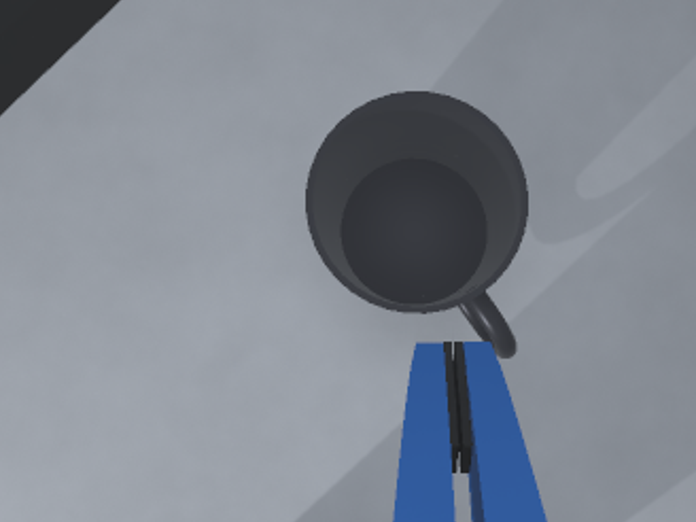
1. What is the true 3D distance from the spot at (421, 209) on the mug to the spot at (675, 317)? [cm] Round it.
My estimate is 17 centimetres.
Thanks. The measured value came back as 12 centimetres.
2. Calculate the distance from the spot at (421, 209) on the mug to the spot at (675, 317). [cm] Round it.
I'll go with the given 12 centimetres.
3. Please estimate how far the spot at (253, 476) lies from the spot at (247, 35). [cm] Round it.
I get 19 centimetres.
